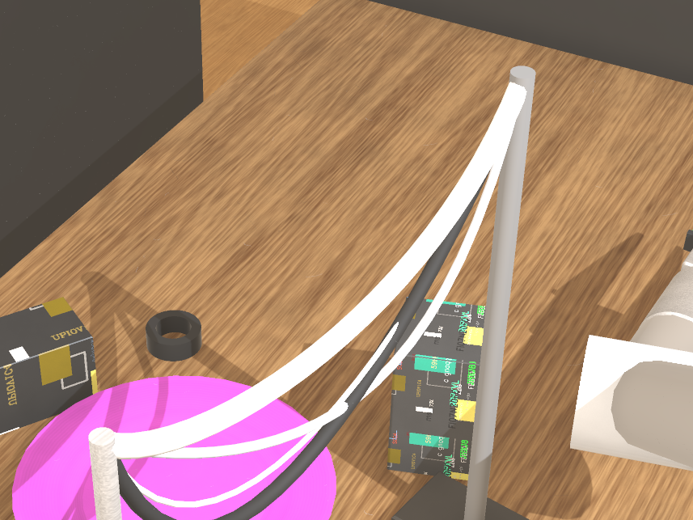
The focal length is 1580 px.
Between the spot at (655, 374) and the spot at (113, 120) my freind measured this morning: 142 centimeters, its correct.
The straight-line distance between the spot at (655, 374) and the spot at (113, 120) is 142 centimeters.
